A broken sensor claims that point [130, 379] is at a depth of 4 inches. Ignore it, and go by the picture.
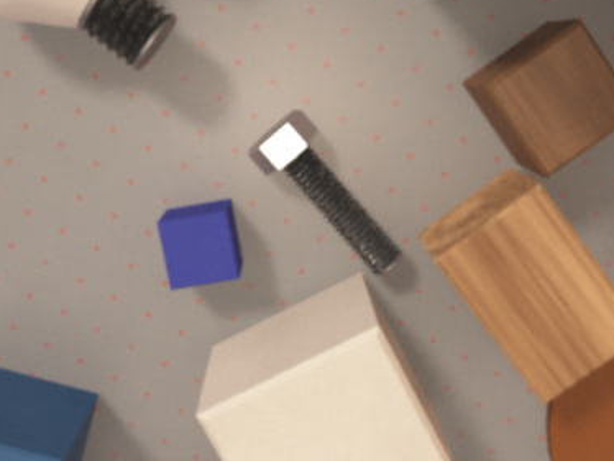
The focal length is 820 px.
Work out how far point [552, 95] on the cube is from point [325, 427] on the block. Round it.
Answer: 4 inches
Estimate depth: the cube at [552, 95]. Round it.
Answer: 7 inches
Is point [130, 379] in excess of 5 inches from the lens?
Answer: yes
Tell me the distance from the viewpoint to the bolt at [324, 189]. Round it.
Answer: 8 inches
